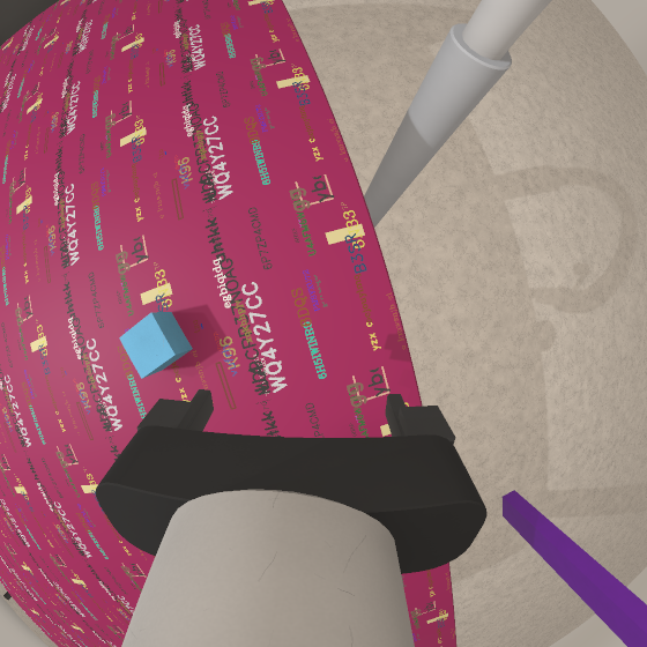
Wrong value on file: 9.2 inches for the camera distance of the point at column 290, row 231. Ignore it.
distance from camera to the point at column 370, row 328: 10.5 inches
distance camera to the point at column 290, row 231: 10.3 inches
